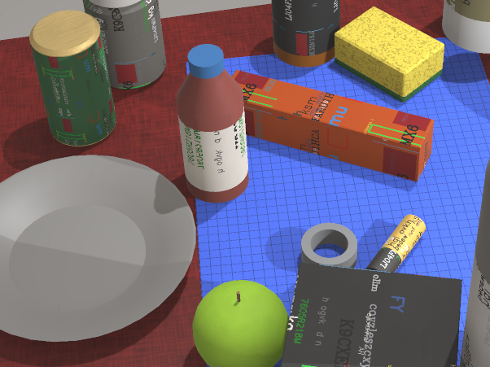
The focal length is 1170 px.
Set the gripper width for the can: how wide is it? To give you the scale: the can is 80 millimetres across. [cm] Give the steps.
Actual size ≈ 8.0 cm (your figure)
There's nothing to calculate: the width is 8.0 cm.
